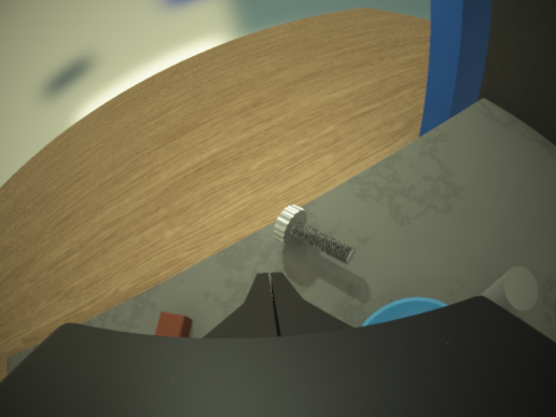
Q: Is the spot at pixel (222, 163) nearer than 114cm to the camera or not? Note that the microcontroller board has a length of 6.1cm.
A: No
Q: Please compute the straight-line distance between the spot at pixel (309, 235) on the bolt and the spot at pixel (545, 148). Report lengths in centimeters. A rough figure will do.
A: 43cm
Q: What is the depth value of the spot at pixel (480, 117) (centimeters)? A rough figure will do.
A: 31cm
